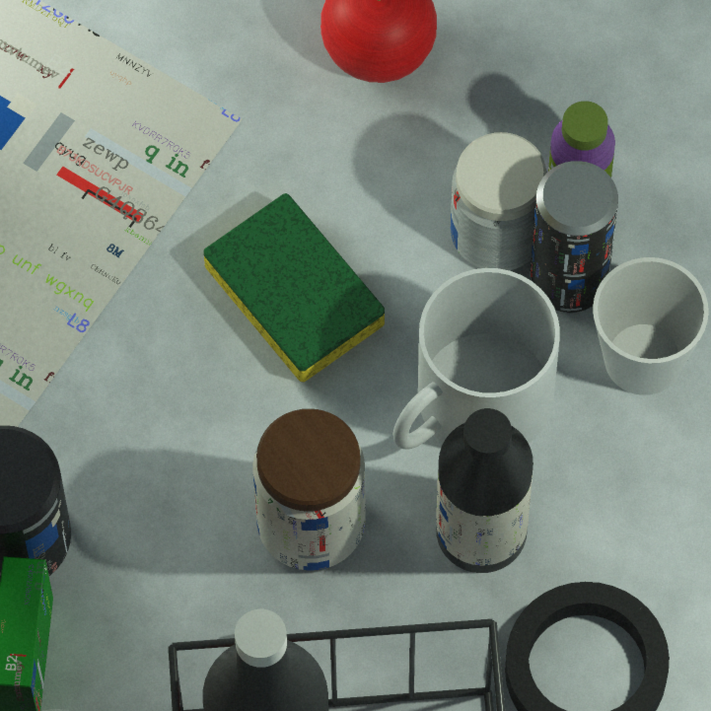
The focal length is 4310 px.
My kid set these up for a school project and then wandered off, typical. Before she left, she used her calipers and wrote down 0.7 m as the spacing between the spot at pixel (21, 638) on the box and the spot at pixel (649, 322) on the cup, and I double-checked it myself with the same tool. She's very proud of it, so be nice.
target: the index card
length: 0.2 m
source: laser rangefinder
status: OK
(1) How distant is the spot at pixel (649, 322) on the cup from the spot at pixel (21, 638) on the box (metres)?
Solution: 0.7 m
